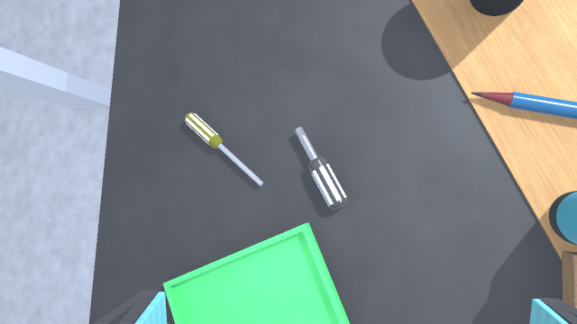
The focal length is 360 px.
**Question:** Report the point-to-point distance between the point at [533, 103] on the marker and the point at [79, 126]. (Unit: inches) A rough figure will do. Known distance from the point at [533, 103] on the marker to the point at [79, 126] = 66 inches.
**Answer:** I'll go with the given 66 inches.

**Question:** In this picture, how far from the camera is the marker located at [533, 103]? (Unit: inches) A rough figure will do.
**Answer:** 12 inches from the camera.

